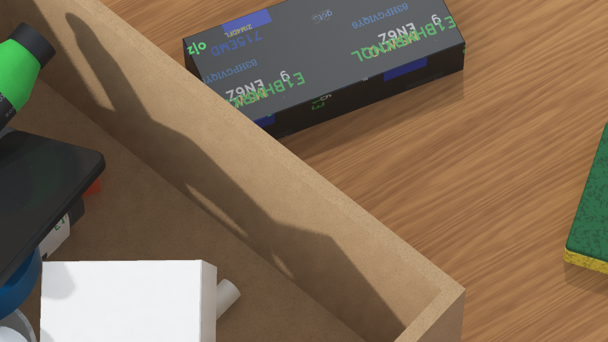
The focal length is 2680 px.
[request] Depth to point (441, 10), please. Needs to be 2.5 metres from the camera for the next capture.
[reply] 1.85 metres
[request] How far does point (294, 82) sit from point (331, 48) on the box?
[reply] 0.04 metres
